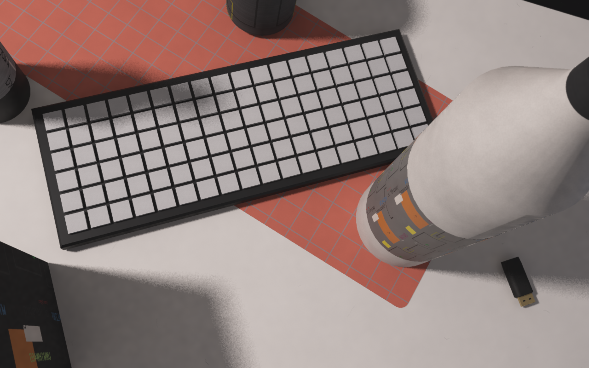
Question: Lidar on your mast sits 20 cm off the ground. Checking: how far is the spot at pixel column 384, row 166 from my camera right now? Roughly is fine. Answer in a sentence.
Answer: Relative to the camera, the spot at pixel column 384, row 166 sits at a depth of 56 cm.

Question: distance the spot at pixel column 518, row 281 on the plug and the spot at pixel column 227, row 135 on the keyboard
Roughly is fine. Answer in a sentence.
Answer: The 3D distance between the spot at pixel column 518, row 281 on the plug and the spot at pixel column 227, row 135 on the keyboard comes to 30 cm.

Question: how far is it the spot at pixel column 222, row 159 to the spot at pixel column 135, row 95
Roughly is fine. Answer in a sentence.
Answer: The 3D distance between the spot at pixel column 222, row 159 and the spot at pixel column 135, row 95 comes to 10 cm.

